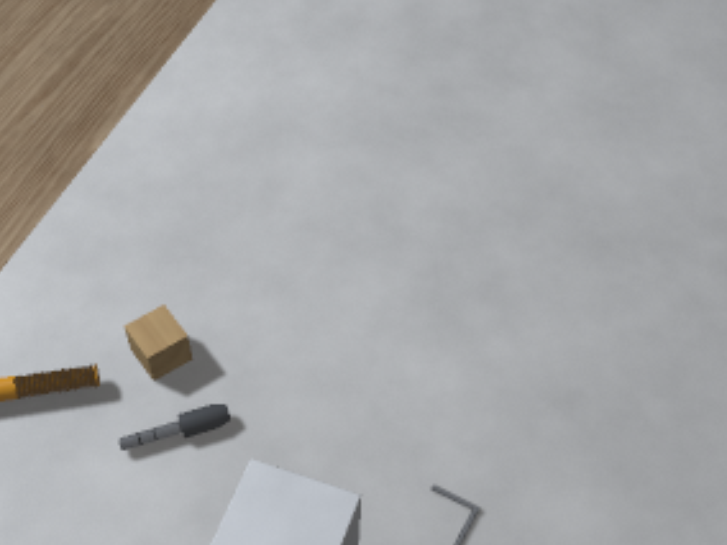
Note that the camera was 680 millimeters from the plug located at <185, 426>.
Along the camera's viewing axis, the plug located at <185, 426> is 680 millimeters out.
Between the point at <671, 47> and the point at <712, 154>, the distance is 119 millimeters.
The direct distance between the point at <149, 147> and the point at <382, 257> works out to 197 millimeters.
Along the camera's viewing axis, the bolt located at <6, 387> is 688 millimeters out.
